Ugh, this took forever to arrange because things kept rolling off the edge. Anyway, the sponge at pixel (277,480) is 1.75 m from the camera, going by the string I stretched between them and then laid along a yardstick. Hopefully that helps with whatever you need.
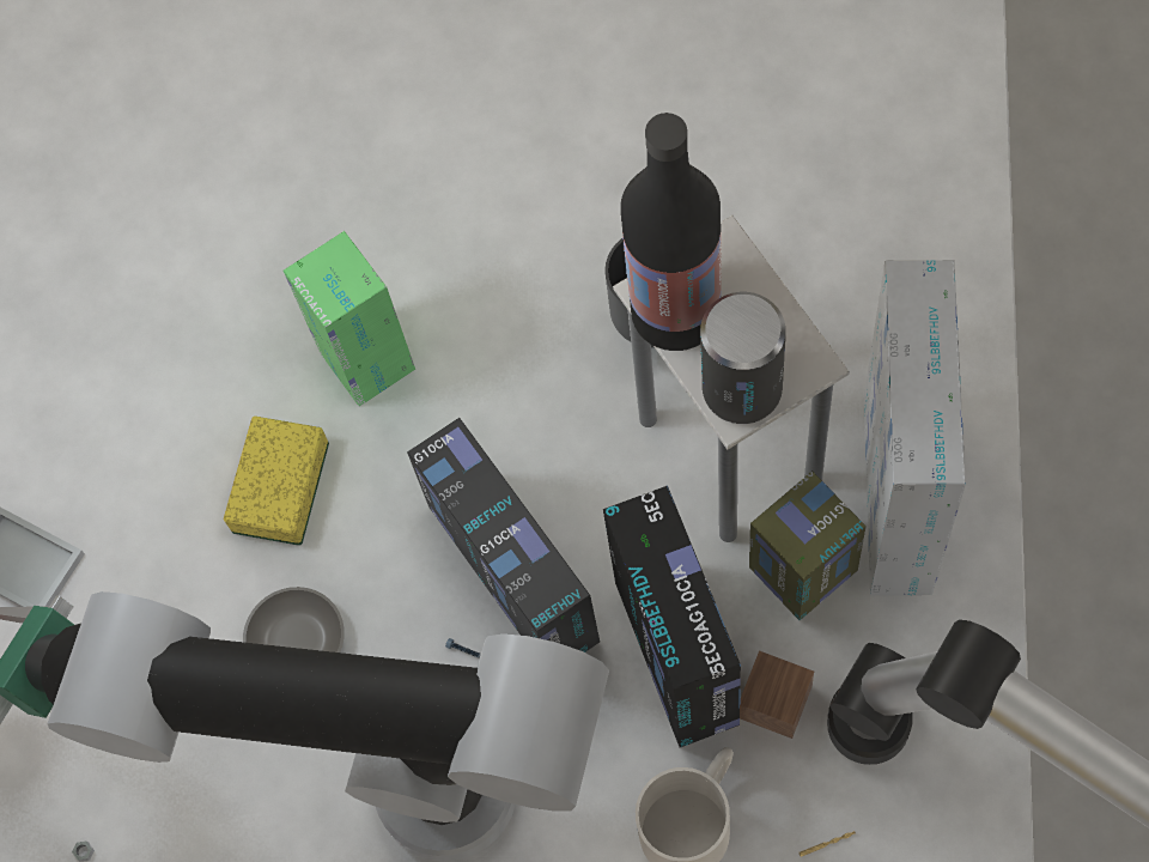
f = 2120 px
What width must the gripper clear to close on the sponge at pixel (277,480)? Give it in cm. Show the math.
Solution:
Distance from the camera = 175.0 cm (your figure)
Edge pixels: (237, 469), (315, 490)
Span in the image = √((315 - 237)² + (490 - 469)²) = 81 px
Physical span = distance from the camera × span in the image / focal length = 175.0 × 81 / 2120 = 6.7 cm
